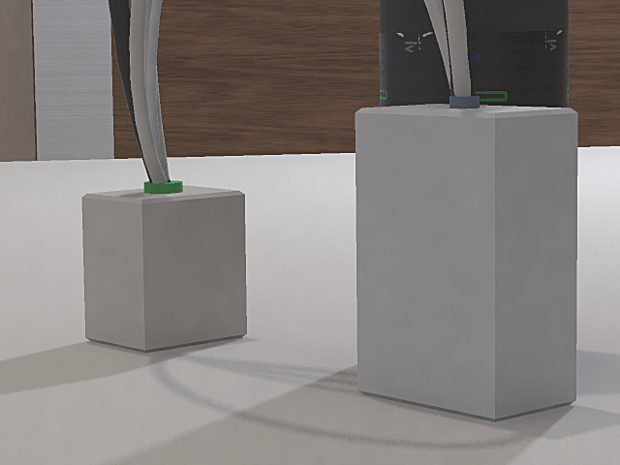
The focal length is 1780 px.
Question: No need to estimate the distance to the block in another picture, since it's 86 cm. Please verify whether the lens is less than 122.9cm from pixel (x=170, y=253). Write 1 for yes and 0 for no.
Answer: 1

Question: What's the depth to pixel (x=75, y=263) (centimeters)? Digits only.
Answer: 120.7

